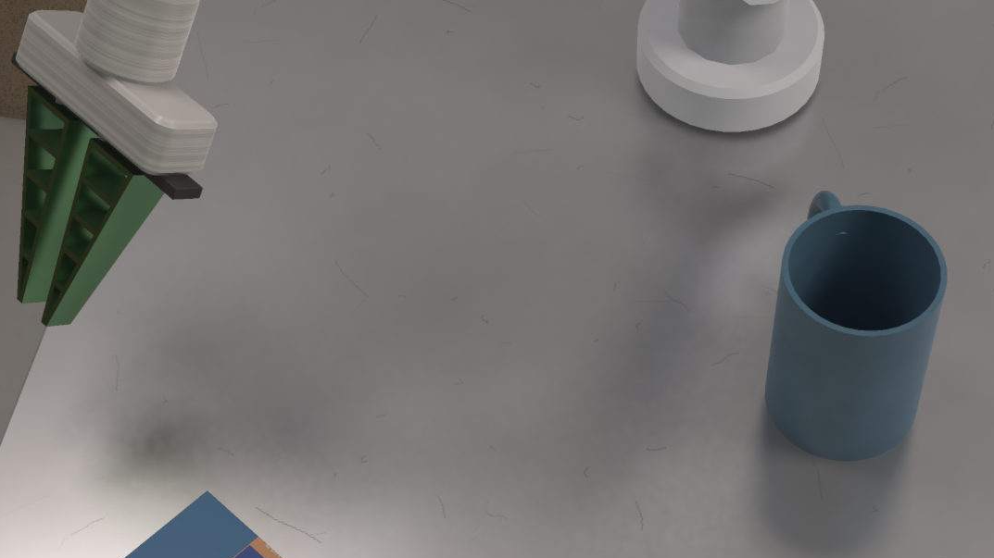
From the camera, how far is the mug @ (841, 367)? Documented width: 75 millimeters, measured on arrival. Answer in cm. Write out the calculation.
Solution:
Physical size ≈ 7.5 cm (as stated)
Edges: (776, 312), (931, 349)
Size in pixels = sqrt((931 - 776)^2 + (349 - 312)^2) = 159 px
Focal length ≈ 2200 px
Distance from the camera = focal length * physical size / size in pixels = 2200 * 7.5 / 159 = 103.8 cm
